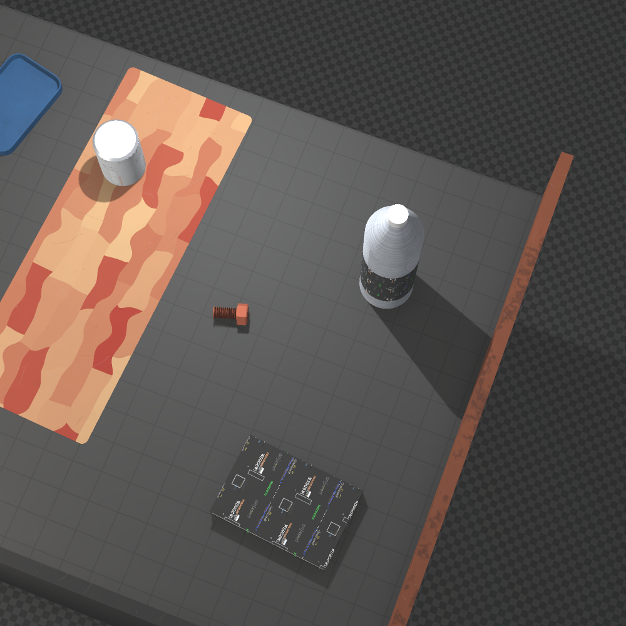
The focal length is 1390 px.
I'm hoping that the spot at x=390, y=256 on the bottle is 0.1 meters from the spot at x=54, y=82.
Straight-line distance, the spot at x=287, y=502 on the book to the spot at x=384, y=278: 0.4 meters.
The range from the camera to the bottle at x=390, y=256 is 2 meters.
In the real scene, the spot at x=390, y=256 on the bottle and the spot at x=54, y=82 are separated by 0.7 meters, point to point.
